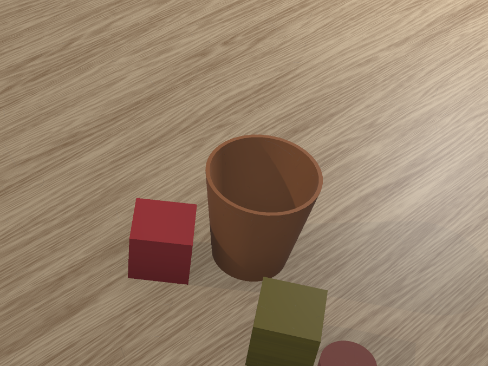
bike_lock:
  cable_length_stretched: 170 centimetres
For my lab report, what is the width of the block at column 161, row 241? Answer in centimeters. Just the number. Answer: 4.7
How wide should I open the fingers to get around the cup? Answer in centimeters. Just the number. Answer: 7.8
